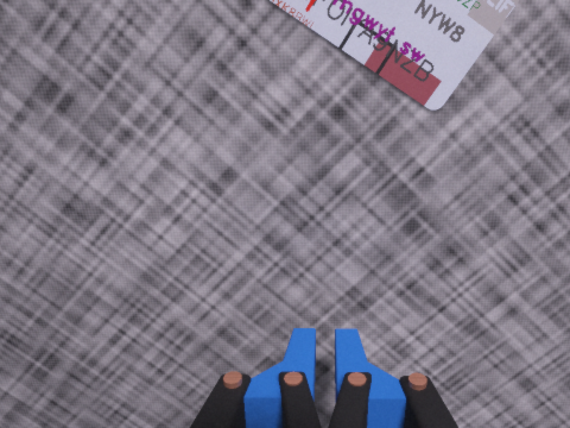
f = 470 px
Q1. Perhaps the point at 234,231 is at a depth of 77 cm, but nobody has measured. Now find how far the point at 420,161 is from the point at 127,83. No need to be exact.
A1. It's about 9 cm.

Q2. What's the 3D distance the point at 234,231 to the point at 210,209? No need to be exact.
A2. It's about 1 cm.

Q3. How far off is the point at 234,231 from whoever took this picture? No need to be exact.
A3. Somewhere near 16 cm.

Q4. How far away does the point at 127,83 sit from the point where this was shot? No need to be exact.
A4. Estimated at 14 cm.

